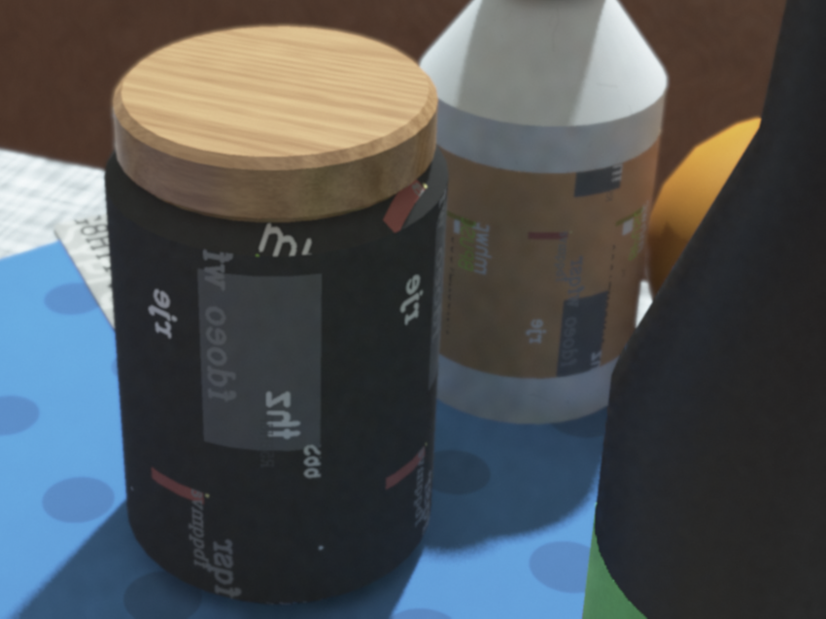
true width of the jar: 73mm
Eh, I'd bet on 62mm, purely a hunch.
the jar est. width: 73mm
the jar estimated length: 133mm
